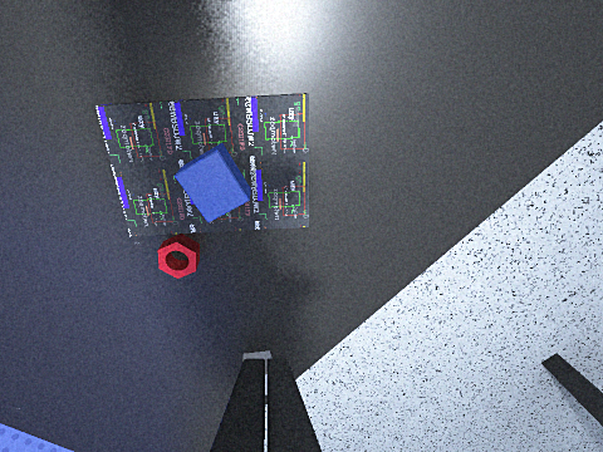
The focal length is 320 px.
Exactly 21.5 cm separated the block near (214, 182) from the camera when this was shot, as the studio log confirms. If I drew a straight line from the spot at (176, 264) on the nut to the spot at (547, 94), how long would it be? about 33.3 cm
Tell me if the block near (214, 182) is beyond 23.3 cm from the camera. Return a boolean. false
